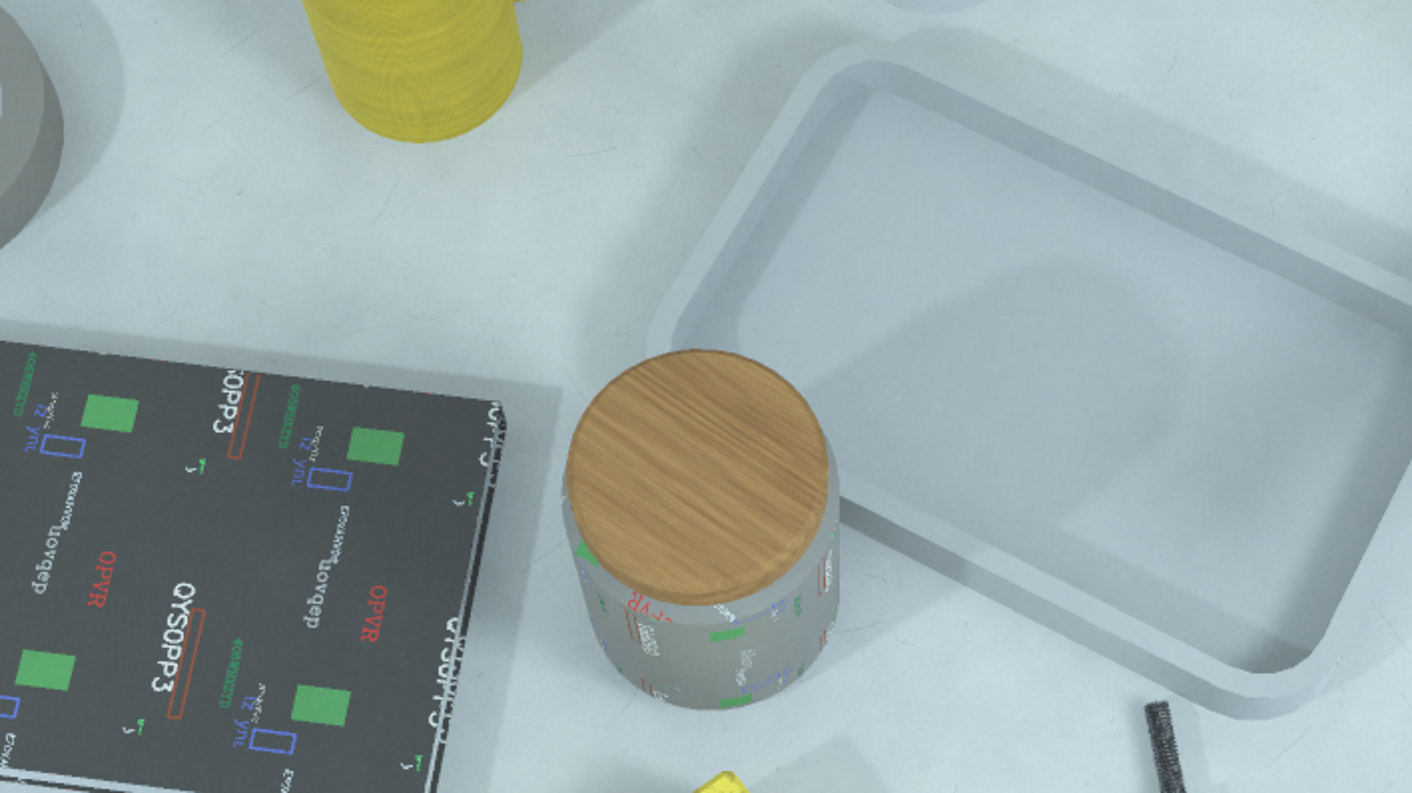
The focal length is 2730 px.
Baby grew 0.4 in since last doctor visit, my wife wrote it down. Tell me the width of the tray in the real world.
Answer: 6 in.
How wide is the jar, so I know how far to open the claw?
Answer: 3 in.
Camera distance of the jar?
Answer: 28.9 in.
